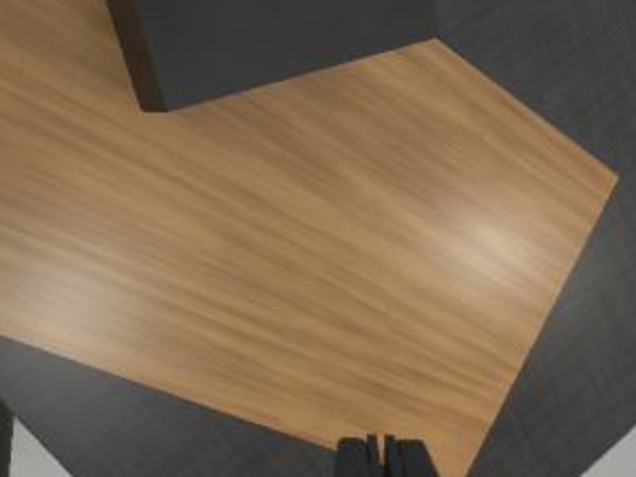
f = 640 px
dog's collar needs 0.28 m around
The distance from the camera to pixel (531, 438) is 0.398 m.
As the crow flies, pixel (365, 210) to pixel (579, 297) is 0.159 m.
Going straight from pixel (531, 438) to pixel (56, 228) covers 0.303 m.
